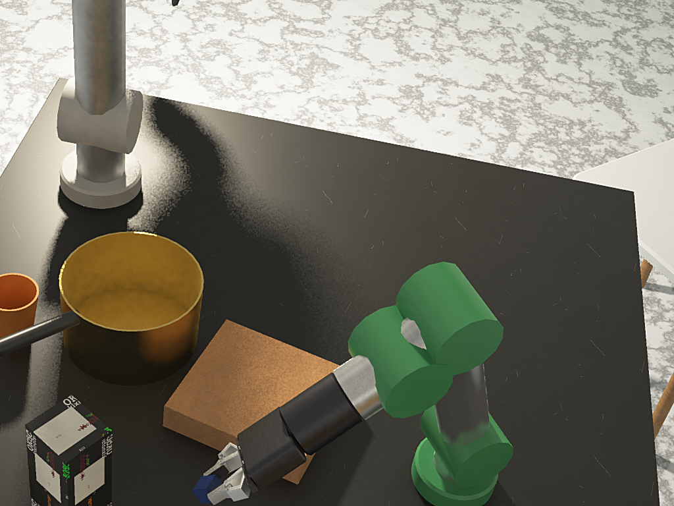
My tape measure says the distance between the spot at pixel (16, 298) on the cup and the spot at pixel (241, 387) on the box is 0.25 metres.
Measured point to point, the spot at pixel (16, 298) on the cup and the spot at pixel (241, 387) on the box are 0.25 metres apart.
